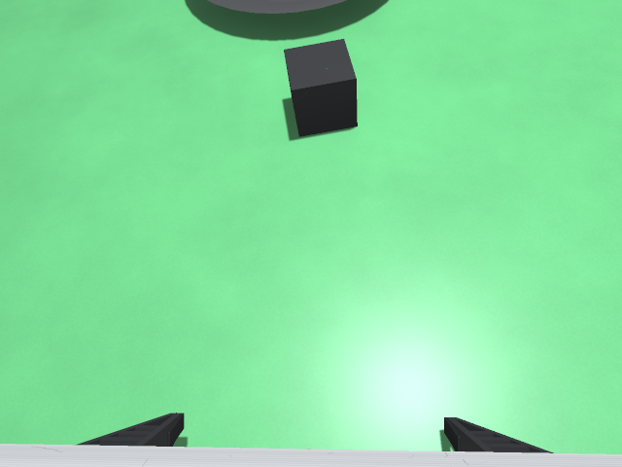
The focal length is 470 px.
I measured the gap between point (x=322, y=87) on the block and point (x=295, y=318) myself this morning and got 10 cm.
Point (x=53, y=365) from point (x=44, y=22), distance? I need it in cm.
23.6 cm.

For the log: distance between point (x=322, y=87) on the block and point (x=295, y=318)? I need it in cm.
10 cm.

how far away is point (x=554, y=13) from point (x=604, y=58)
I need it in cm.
4.3 cm.

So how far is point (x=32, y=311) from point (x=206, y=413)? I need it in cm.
8.7 cm.

